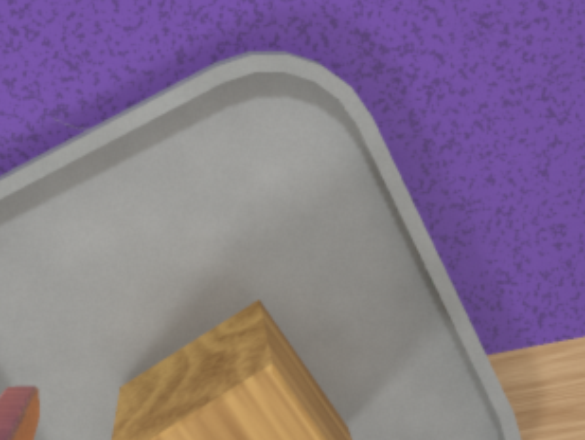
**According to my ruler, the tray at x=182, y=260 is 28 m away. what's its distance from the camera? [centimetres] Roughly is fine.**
About 28 cm, going by the photo. Is 28 m a typo?

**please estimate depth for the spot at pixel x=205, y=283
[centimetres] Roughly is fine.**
28 cm

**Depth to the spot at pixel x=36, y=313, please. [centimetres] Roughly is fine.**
28 cm

